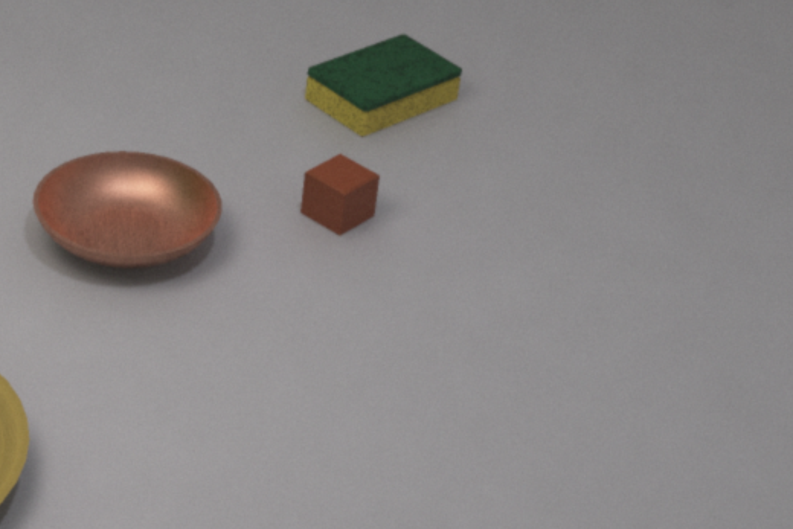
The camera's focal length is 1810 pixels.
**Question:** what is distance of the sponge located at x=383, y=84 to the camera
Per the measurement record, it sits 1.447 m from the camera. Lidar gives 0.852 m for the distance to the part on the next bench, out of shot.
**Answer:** 1.447 m

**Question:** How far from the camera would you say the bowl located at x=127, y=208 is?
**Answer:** 1.314 m

